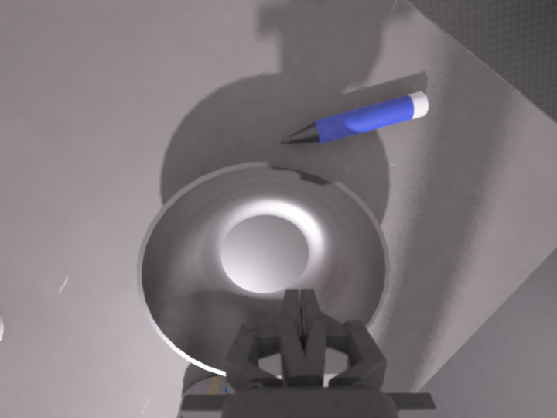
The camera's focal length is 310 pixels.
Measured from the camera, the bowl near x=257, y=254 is 9.4 in away.
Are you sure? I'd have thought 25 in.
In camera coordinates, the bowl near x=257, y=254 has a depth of 9.4 in.
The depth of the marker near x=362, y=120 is 7.8 in.
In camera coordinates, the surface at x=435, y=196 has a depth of 9.3 in.
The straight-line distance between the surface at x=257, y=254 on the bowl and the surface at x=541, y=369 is 66.8 in.
